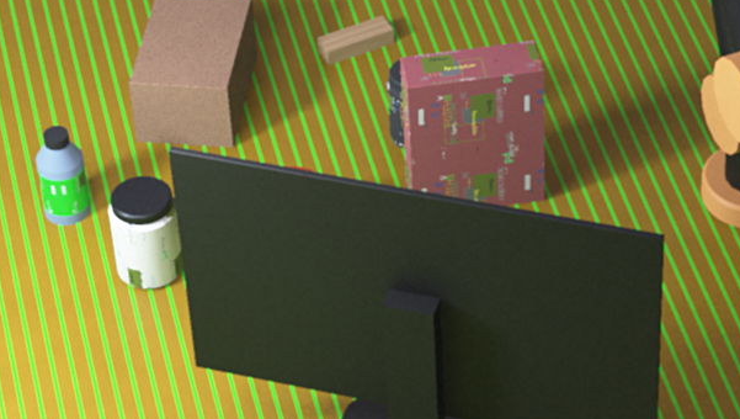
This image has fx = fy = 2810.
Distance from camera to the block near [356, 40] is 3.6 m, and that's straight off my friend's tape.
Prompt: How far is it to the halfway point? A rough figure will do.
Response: That would be 1.8 m.

